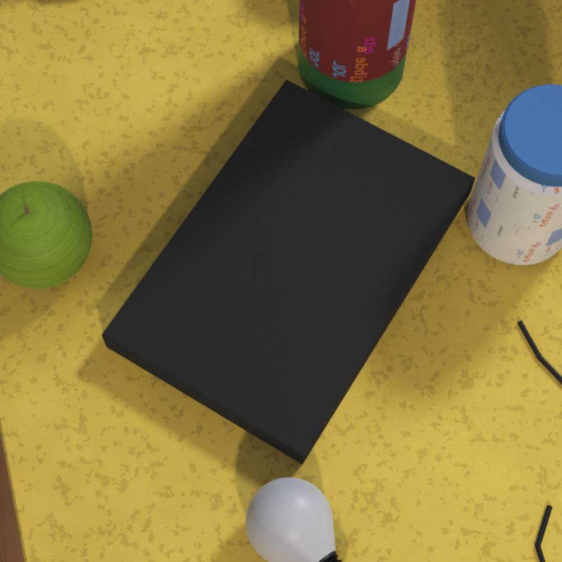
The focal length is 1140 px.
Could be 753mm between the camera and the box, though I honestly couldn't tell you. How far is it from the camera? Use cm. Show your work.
Actual span: about 17.2 cm
Opposite edges: (196, 204), (389, 323)
Apparent span = sqrt((389 - 196)^2 + (323 - 204)^2) = 227 px
Depth = focal length * actual span / apparent span = 1140 * 17.2 / 227 = 86.4 cm
